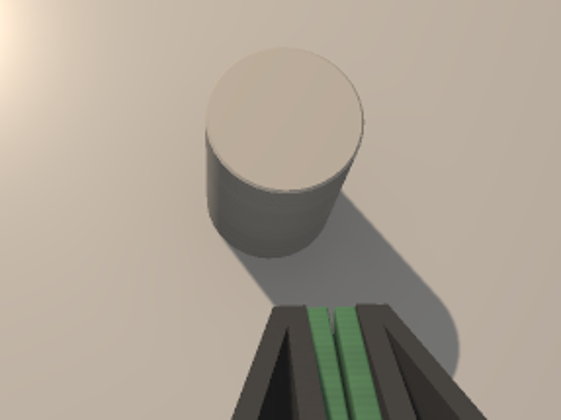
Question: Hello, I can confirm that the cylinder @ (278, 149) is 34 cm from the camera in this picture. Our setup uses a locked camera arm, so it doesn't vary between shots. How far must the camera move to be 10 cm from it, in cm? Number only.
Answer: 24

